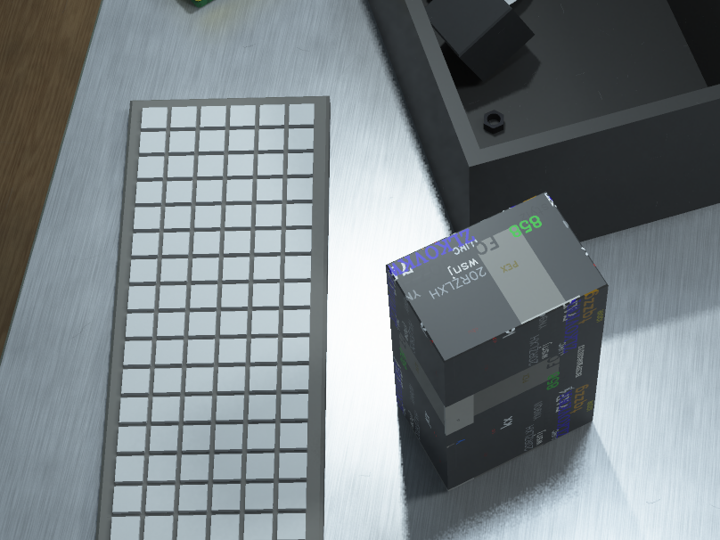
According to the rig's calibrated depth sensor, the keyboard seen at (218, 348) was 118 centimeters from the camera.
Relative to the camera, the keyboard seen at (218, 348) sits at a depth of 118 centimeters.
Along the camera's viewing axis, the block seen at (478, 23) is 124 centimeters out.
